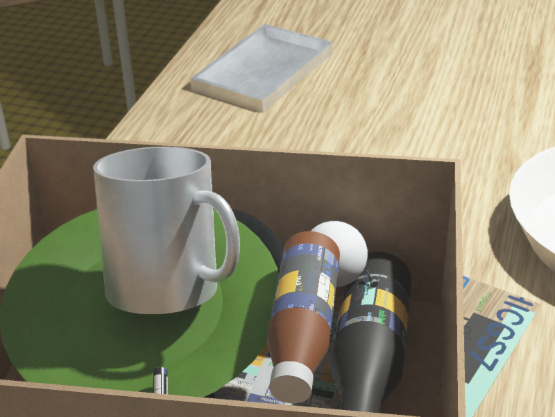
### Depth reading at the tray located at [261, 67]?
Around 1335 millimetres.

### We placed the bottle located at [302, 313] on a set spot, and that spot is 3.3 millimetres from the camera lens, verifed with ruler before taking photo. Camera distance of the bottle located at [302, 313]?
Roughly 711 millimetres. The 3.3 millimetres figure must have the wrong number or unit.

